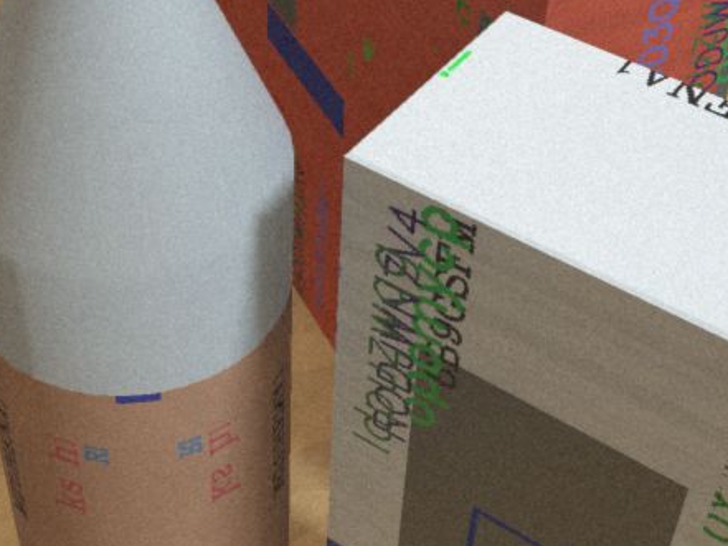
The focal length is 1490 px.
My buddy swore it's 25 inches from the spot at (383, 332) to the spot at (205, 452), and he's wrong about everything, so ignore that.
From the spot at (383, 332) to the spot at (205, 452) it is 2.5 inches.
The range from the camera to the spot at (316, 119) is 18.9 inches.
